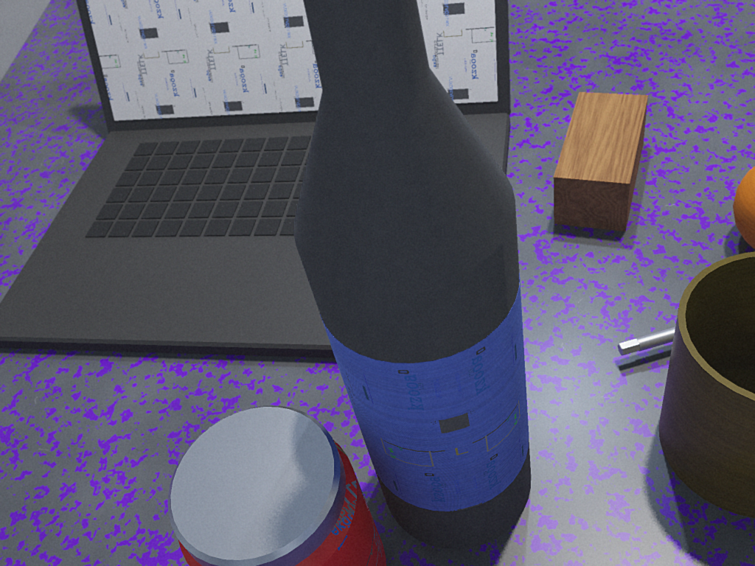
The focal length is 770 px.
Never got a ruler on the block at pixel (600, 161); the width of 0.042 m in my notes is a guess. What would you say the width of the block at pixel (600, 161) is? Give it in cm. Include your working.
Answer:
Distance: about 48.2 cm
Edges: (561, 151), (637, 167)
Span in pixels = sqrt((637 - 561)^2 + (167 - 151)^2) = 78 px
Physical span = distance * span in pixels / focal length = 48.2 * 78 / 770 = 4.9 cm
